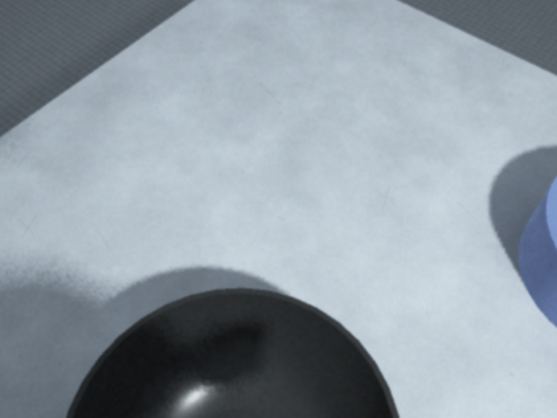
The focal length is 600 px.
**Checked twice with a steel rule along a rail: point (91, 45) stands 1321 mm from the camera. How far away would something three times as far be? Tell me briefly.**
That would be 3963 mm.

